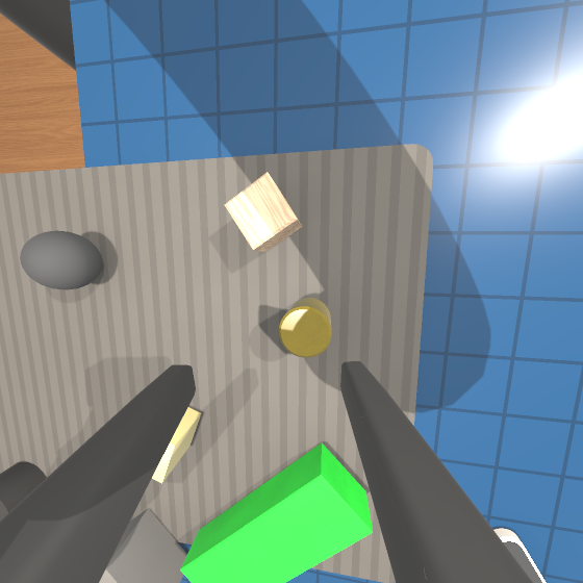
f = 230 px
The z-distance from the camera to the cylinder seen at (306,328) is 13.3 cm.
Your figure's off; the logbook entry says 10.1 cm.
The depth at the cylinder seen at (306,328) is 10.1 cm.
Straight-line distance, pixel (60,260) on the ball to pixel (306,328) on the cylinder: 12.8 cm.
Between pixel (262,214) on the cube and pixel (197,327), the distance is 8.1 cm.
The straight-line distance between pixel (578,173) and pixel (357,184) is 9.6 cm.
